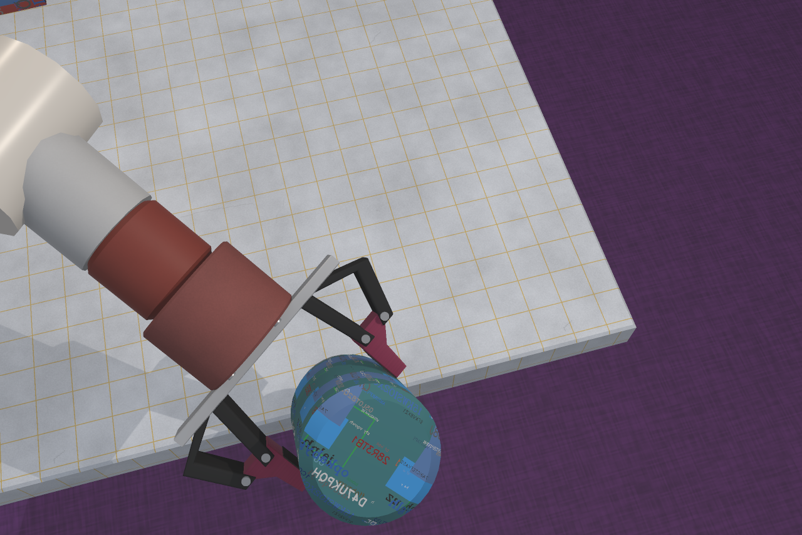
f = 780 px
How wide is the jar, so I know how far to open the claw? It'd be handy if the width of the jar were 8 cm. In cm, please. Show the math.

Depth: about 35.6 cm
Edge pixels: (296, 450), (435, 426)
Size in the image = sqrt((435 - 296)^2 + (450 - 426)^2) = 141 px
True size = depth * size in the image / focal length = 35.6 * 141 / 780 = 6.4 cm
